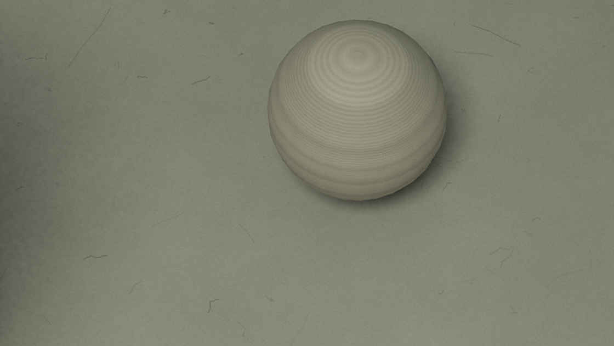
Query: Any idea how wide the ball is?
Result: Roughly 41mm.
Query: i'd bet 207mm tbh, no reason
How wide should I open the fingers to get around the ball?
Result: Just about 41mm.
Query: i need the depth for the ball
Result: The camera is 299mm from the ball.
